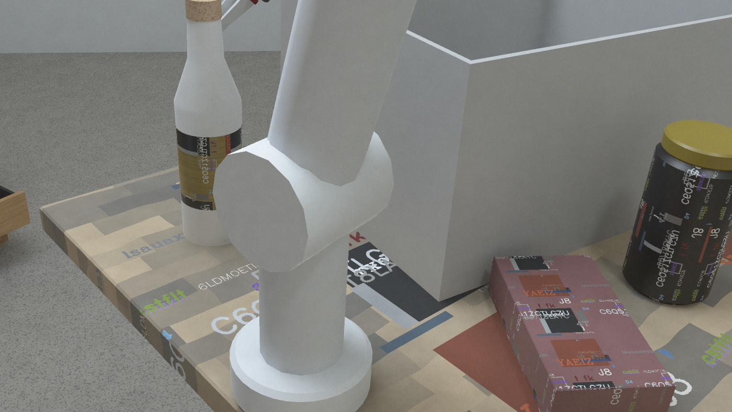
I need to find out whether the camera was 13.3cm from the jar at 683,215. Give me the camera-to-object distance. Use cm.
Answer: 64.2
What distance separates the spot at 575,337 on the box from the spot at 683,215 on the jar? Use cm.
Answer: 15.4
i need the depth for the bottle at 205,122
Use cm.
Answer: 66.5
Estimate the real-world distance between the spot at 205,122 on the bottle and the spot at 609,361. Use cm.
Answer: 38.6
